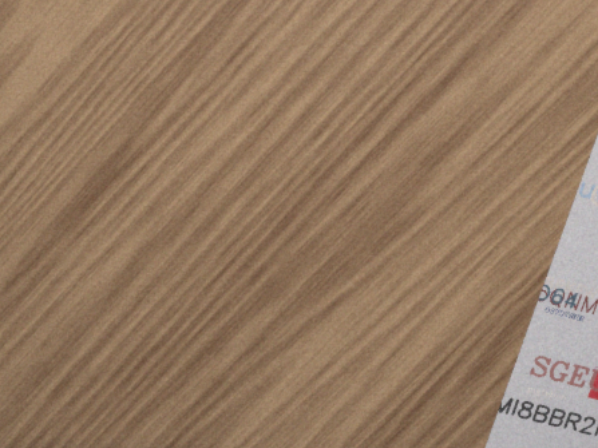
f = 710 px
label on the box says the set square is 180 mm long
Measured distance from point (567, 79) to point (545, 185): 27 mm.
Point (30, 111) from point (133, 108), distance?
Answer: Straight line: 26 mm.
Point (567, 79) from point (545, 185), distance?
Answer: 27 mm
